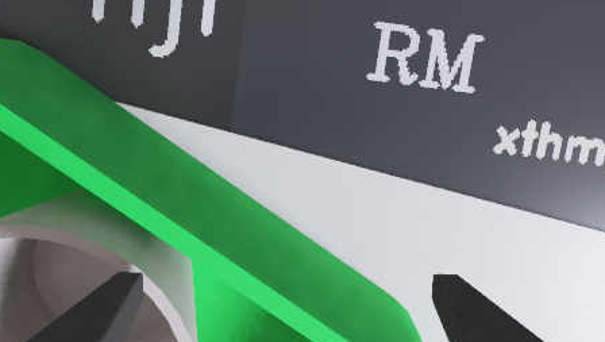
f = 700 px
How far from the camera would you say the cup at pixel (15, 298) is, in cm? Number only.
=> 23.2
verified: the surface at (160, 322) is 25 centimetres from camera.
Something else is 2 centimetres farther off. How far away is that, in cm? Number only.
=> 27
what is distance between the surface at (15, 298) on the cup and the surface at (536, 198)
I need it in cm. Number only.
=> 18.6
